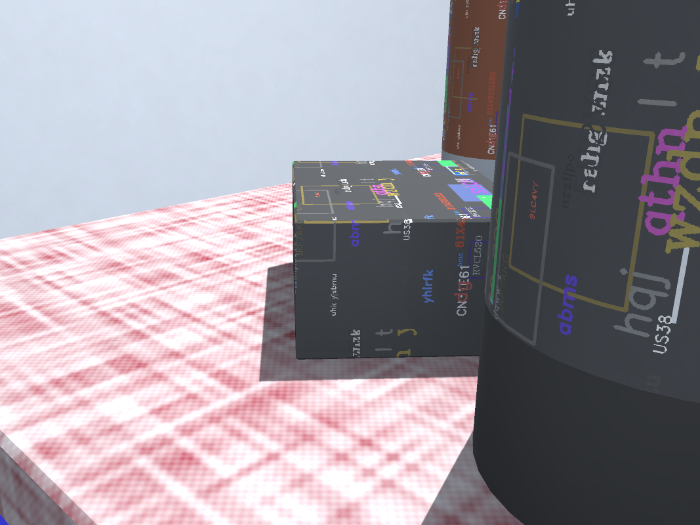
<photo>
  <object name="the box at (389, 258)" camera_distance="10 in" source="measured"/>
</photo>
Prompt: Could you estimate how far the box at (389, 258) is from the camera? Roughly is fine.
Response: 10 in

